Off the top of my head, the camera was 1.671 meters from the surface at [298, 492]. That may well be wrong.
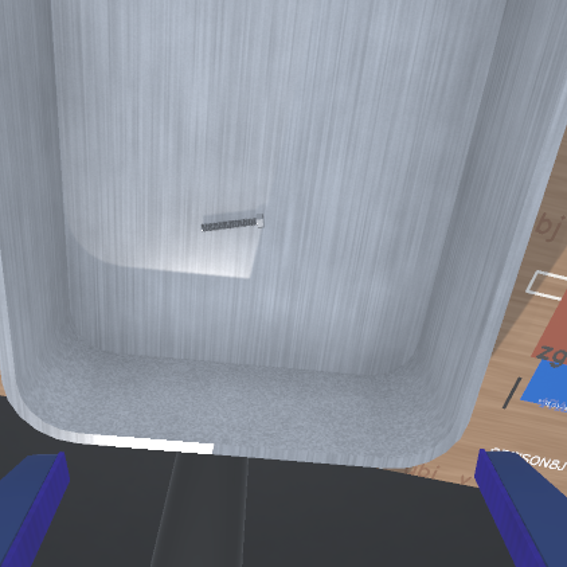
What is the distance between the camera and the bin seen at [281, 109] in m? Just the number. 0.225
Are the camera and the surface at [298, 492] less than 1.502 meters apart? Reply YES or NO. YES
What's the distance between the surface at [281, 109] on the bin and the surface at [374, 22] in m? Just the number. 0.051
